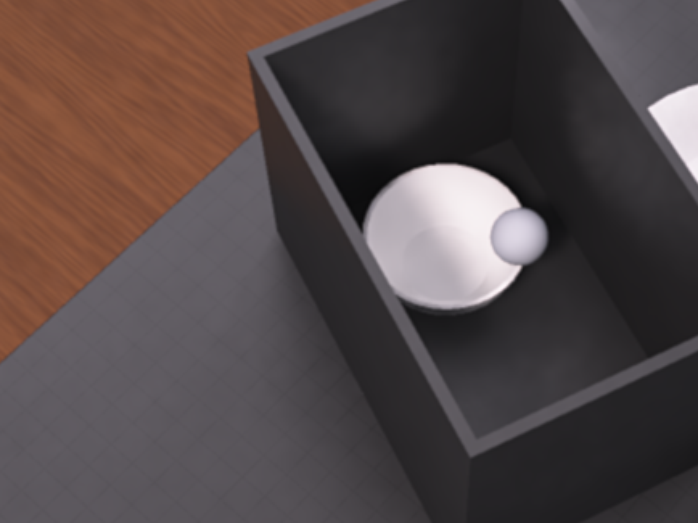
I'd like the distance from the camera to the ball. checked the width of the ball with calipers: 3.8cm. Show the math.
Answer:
Actual size ≈ 3.8 cm (as stated)
Endpoints: (491, 236), (547, 236)
Apparent size = 547 − 491 = 56 px
Focal length ≈ 1570 px
Distance from the camera = focal length × actual size ÷ apparent size = 1570 × 3.8 ÷ 56 = 106.5 cm
